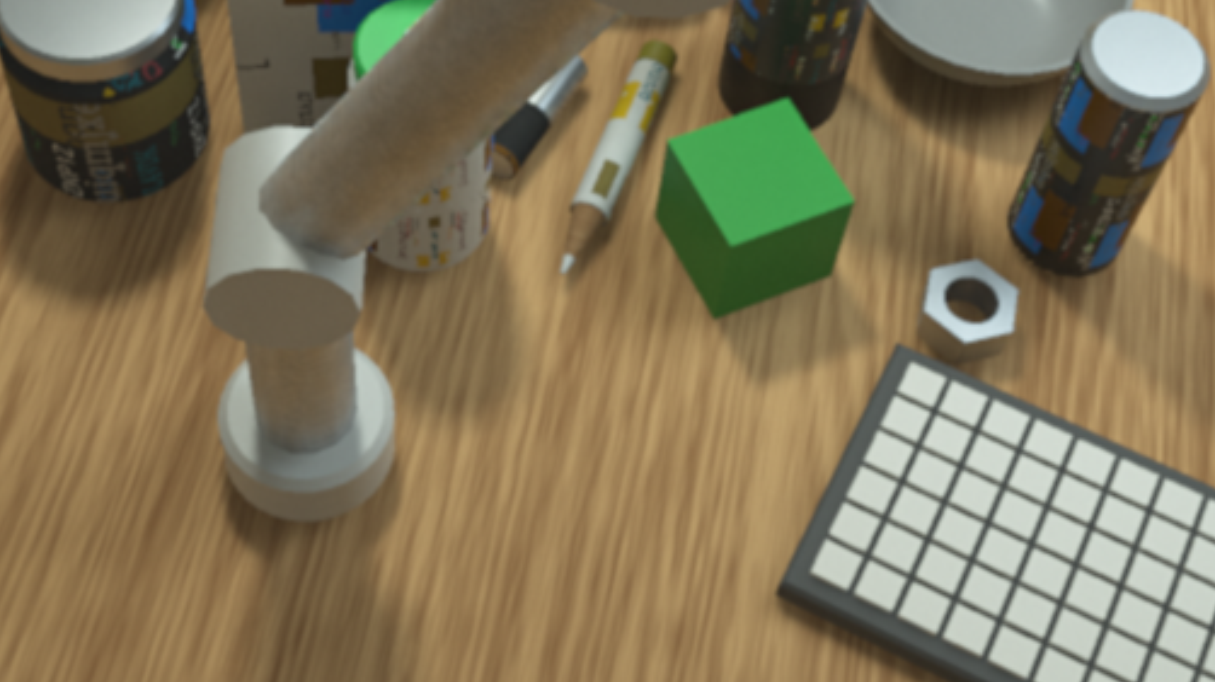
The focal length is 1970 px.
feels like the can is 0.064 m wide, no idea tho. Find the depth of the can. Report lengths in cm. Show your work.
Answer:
Physical size ~ 5.2 cm
Edges: (1049, 116), (1161, 172)
Size in the image = sqrt((1161 - 1049)**2 + (172 - 116)**2) = 125 px
Depth = focal length * physical size / size in the image = 1970 * 5.2 / 125 = 82.0 cm
